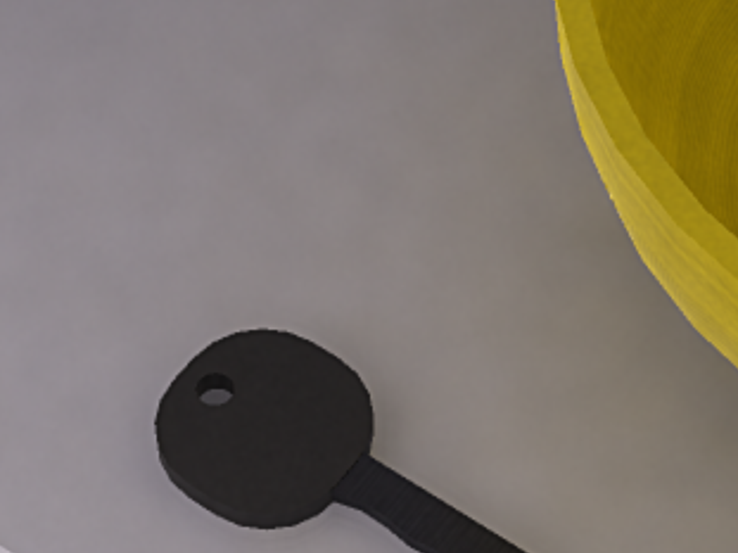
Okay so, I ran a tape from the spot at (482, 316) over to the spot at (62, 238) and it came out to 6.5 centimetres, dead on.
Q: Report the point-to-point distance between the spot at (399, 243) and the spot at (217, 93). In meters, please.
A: about 0.041 metres
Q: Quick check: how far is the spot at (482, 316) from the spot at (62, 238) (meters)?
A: 0.065 metres
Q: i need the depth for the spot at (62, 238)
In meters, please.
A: about 0.38 metres
